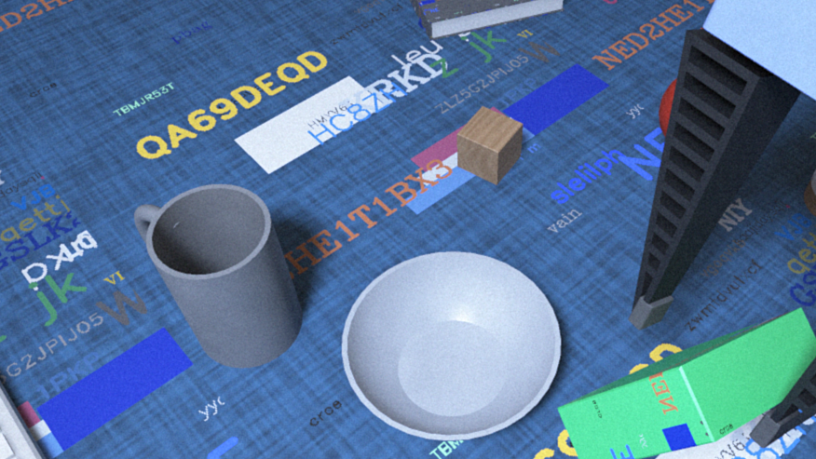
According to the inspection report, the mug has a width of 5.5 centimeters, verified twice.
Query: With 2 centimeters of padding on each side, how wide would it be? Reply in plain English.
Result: It works out to 9.5 centimeters.
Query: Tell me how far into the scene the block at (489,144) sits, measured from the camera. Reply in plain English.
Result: The camera is 47.6 centimeters from the block at (489,144).
